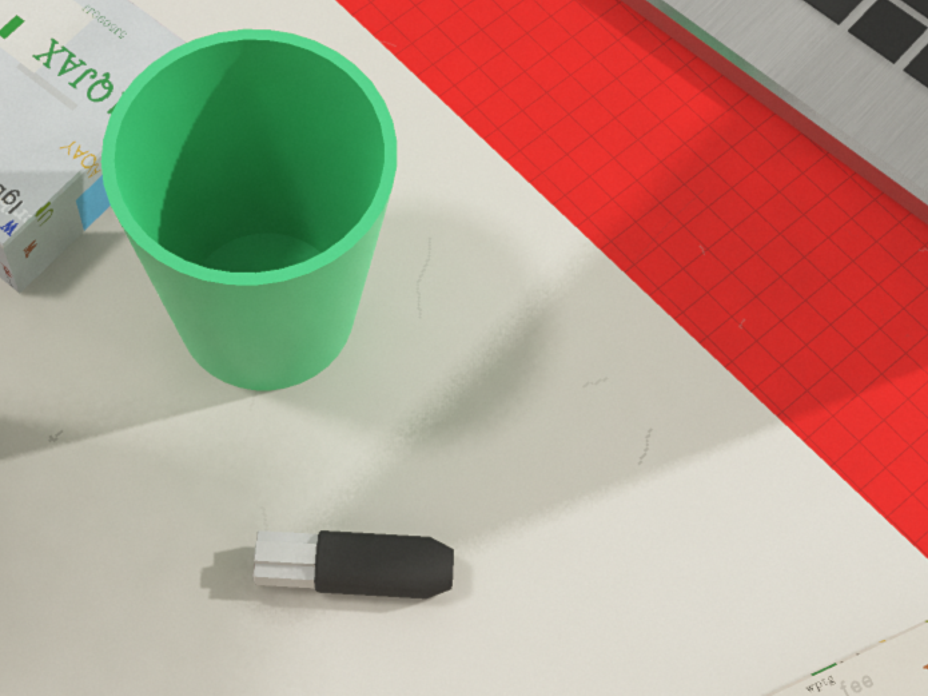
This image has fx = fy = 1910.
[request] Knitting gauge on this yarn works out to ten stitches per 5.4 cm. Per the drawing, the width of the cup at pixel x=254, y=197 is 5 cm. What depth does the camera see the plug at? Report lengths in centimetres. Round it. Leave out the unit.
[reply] 35
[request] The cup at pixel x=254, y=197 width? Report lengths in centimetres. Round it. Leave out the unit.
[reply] 5
